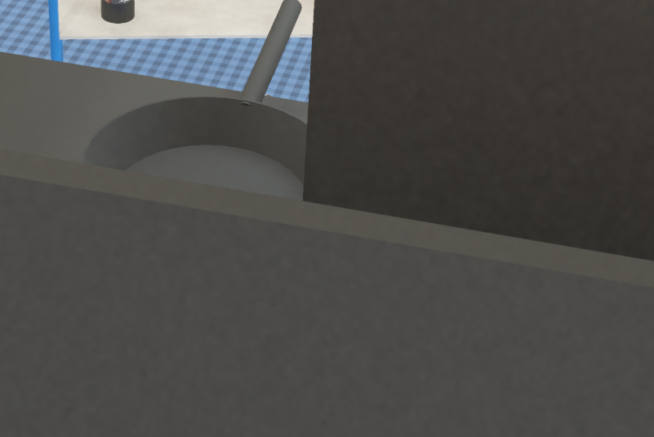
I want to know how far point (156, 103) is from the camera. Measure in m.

1.65 meters

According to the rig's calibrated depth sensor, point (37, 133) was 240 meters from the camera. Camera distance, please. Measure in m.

That 240 meters doesn't fit this picture. I'd estimate 1.68 meters.

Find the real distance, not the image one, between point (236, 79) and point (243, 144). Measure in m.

1.82 meters

